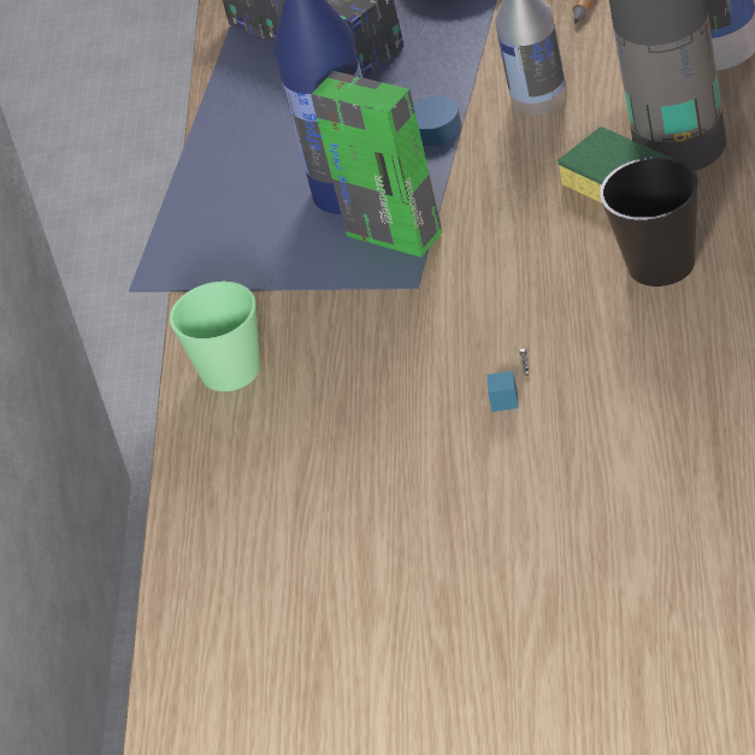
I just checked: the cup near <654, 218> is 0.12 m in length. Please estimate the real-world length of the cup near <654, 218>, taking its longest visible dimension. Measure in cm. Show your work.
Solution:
Physical size: about 12.0 cm (your figure)
So the length is 12.0 cm.
